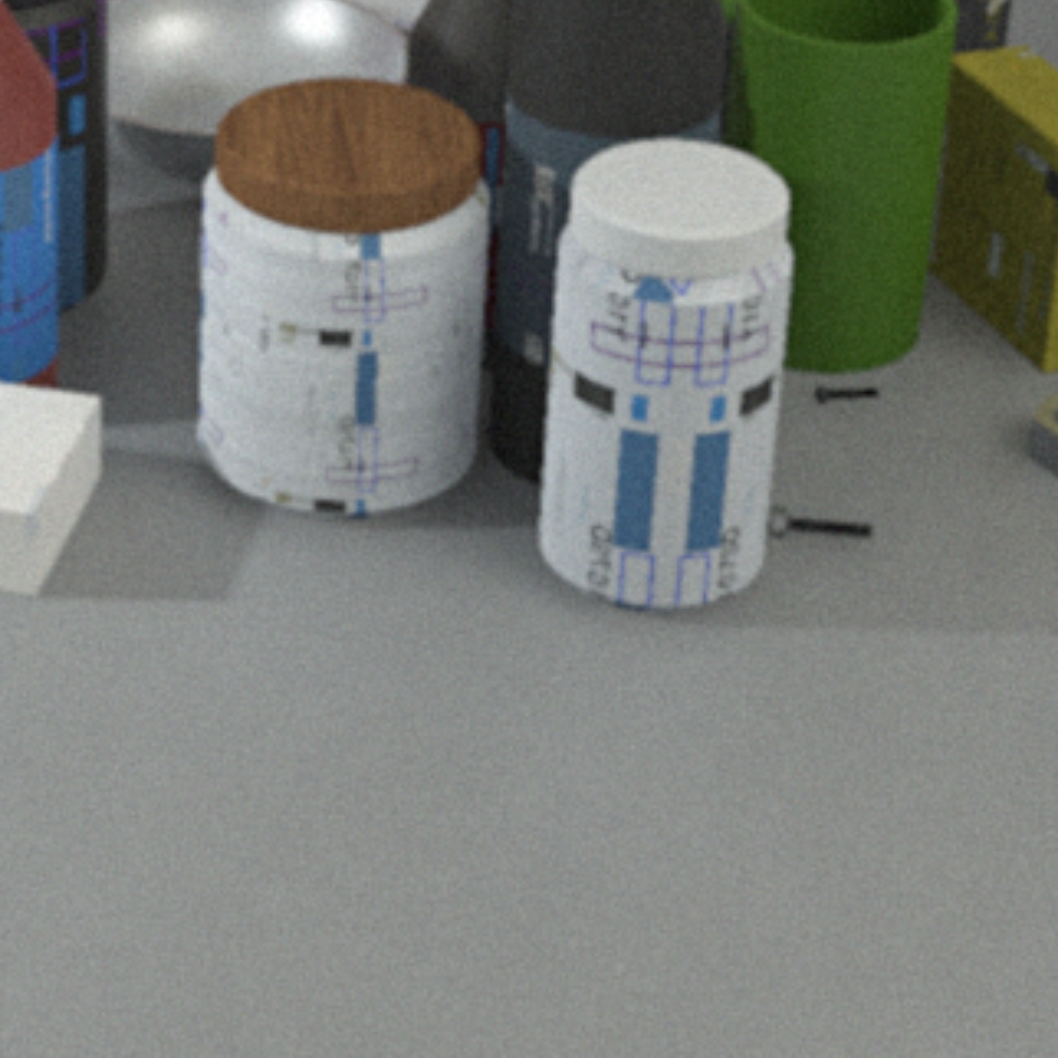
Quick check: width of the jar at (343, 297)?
Close to 7.9 cm.

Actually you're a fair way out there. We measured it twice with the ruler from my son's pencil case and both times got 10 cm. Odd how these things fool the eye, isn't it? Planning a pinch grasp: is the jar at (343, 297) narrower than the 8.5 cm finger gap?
no

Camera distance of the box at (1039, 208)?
The depth is 144 cm.

